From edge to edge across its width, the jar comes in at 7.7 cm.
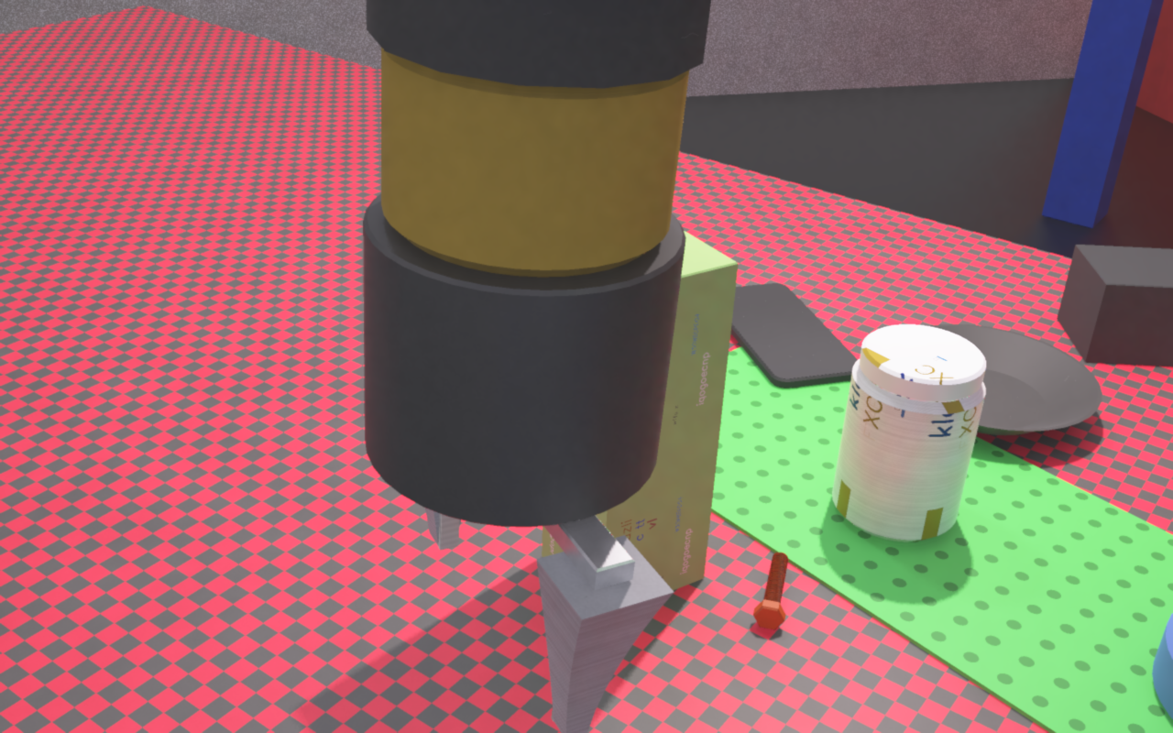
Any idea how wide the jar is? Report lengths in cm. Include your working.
True size = 7.7 cm (as stated)
So the width is 7.7 cm.
